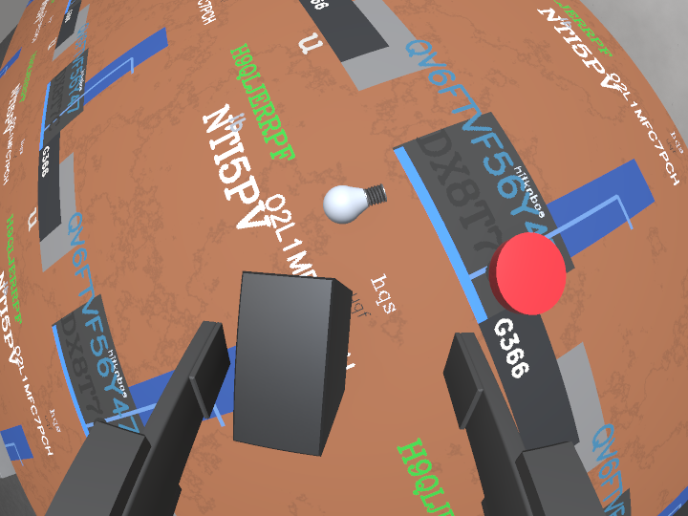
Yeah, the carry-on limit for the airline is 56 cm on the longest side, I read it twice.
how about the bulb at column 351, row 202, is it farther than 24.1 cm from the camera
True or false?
False.
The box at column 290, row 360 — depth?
Approximately 10.2 cm.
